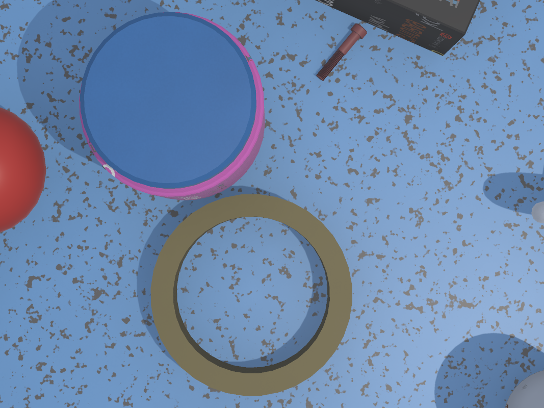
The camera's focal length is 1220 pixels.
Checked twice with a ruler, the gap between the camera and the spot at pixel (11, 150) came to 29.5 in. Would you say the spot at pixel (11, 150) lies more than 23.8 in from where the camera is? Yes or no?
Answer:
Yes
